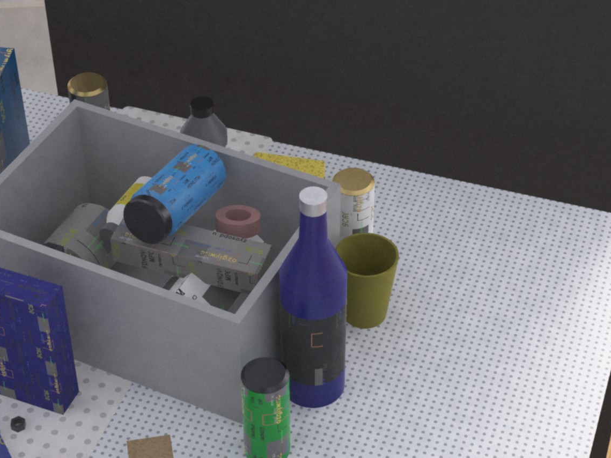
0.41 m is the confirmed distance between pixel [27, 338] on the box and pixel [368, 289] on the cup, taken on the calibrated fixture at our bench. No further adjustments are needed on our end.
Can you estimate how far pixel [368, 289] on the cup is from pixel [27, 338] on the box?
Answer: 0.41 m
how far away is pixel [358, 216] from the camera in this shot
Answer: approx. 1.87 m
